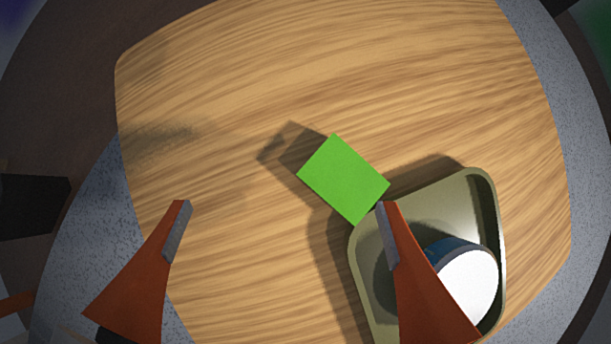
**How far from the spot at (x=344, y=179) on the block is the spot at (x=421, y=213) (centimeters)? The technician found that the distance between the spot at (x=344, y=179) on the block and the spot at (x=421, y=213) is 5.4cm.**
5.4

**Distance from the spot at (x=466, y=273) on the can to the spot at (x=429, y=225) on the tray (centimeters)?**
3.7

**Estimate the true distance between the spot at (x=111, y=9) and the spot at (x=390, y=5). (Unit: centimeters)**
157.9

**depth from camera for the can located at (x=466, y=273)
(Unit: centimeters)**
9.2

